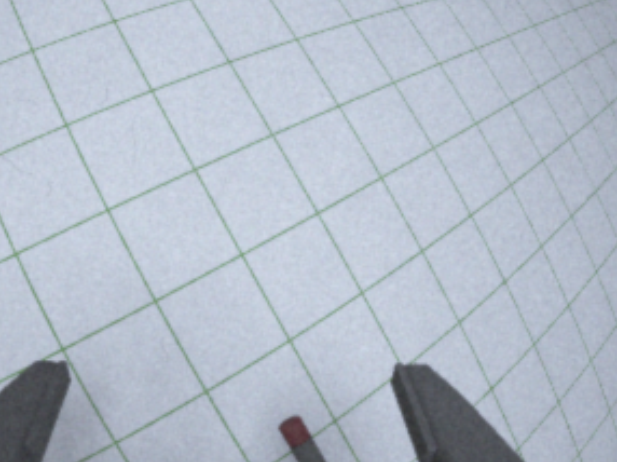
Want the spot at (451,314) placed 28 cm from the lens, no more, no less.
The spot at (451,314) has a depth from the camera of 29 cm.
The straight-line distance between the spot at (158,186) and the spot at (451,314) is 17.6 cm.
